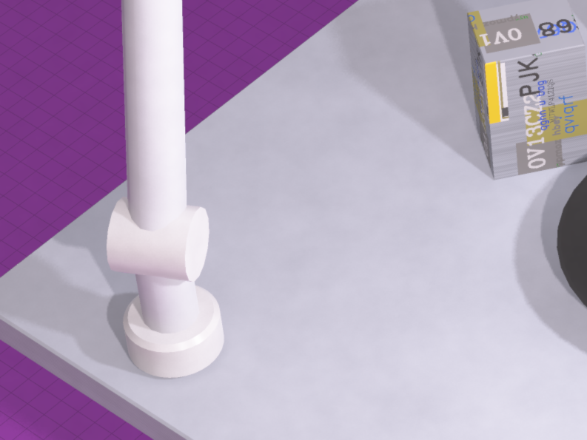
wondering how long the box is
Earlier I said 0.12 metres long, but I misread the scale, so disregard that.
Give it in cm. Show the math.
Distance ≈ 274.1 cm
Edges: (514, 4), (546, 168)
Apparent size = √((546 - 514)² + (168 - 4)²) = 167 px
Focal length ≈ 3580 px
True size = distance × apparent size / focal length = 274.1 × 167 / 3580 = 12.8 cm
